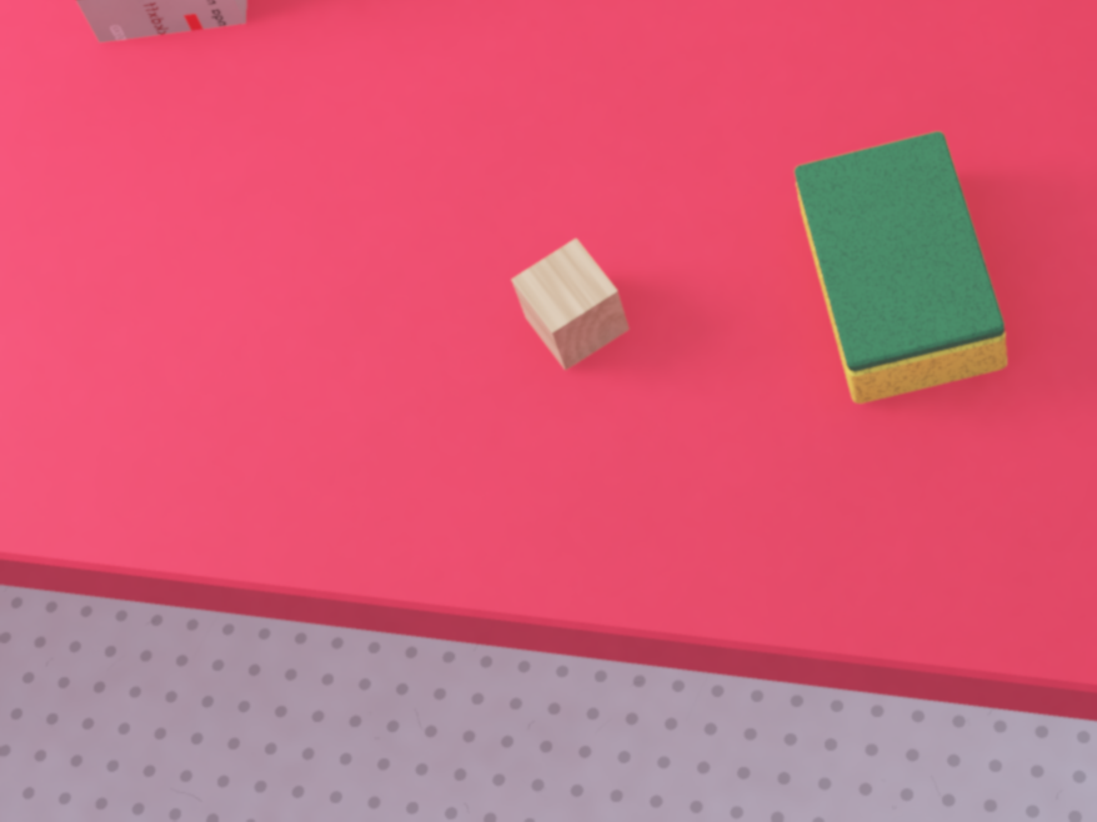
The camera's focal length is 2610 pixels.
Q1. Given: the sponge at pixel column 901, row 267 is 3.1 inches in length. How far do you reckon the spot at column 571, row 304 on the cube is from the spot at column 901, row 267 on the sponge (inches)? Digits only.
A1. 4

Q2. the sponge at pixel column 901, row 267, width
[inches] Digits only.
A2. 2

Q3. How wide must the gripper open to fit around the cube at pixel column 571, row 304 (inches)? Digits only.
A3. 1.1

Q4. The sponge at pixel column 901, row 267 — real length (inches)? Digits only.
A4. 3.1

